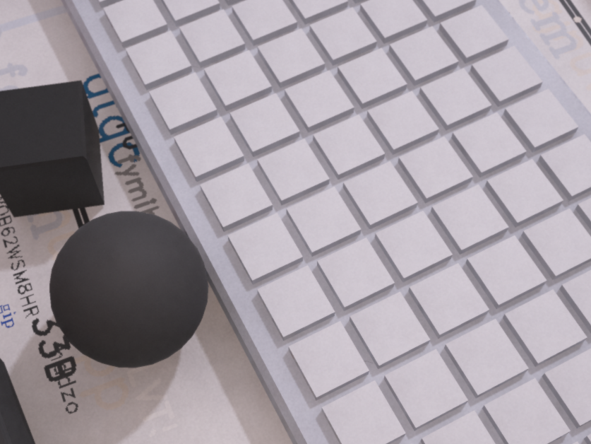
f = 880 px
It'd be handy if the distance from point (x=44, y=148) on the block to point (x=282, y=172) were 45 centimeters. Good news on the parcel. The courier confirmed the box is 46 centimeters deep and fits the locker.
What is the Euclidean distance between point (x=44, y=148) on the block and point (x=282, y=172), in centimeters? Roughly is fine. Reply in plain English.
Between point (x=44, y=148) on the block and point (x=282, y=172), the distance is 7 centimeters.
